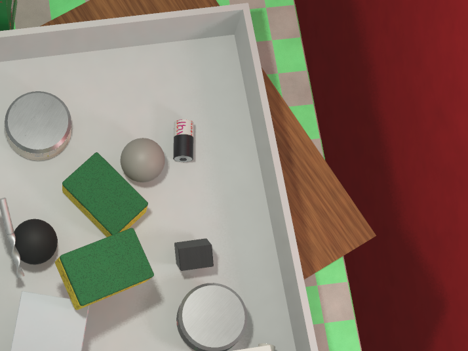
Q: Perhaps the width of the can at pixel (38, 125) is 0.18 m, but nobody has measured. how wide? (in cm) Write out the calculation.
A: Distance ≈ 130.6 cm
Edges: (4, 125), (71, 125)
Size in pixels = 71 - 4 = 67 px
Focal length ≈ 1030 px
Physical size = distance × size in pixels / focal length = 130.6 × 67 / 1030 = 8.5 cm
